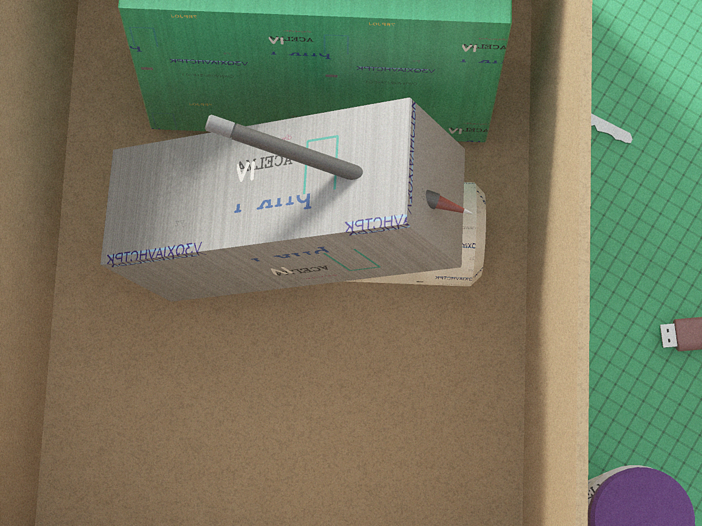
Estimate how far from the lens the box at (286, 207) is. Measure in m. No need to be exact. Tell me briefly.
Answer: The range from the camera to the box at (286, 207) is 0.8 meters.
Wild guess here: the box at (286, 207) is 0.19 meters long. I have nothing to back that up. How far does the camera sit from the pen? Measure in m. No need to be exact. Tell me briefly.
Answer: The pen has a depth from the camera of 0.78 meters.
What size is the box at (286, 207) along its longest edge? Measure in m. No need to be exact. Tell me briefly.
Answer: The span of the box at (286, 207) along its longest direction is 0.2 meters.
